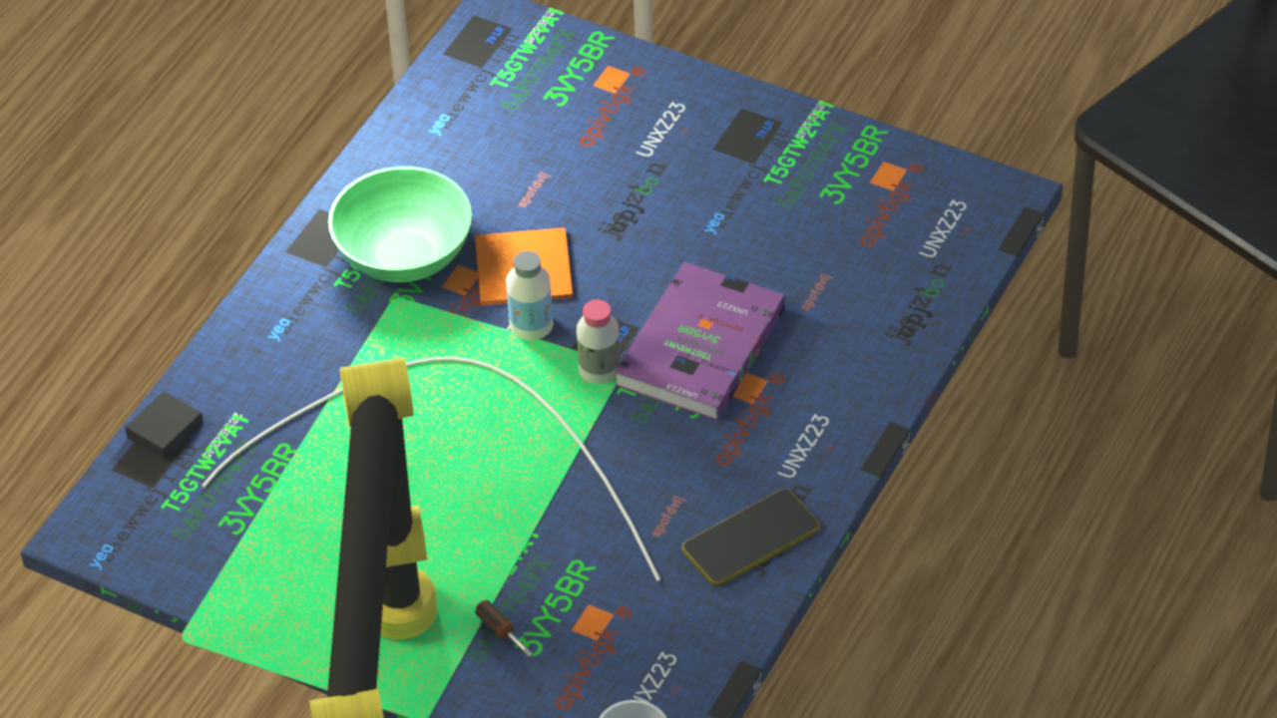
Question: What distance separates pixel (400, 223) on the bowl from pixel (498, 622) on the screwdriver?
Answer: approx 61 cm

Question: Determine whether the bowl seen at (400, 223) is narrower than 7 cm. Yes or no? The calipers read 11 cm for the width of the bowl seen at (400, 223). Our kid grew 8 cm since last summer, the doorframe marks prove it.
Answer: No.

